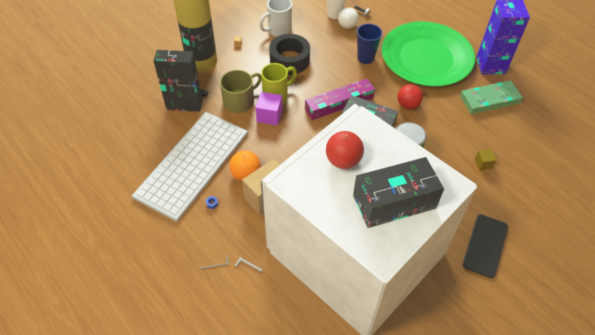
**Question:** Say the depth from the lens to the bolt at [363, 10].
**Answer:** around 1.72 meters

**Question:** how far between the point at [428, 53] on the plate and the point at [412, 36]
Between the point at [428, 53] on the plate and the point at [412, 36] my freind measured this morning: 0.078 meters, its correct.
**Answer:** 0.078 meters

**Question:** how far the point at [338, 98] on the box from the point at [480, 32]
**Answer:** around 0.532 meters

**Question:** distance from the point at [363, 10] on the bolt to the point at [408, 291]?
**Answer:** around 0.907 meters

